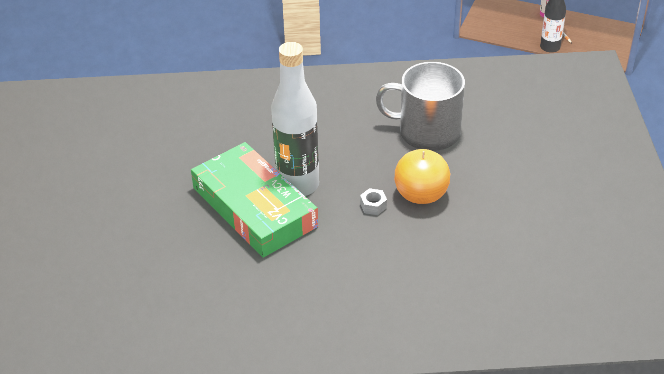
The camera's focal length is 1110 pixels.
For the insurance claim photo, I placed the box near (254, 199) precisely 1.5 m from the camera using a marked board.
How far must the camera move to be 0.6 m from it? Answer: 0.9 m
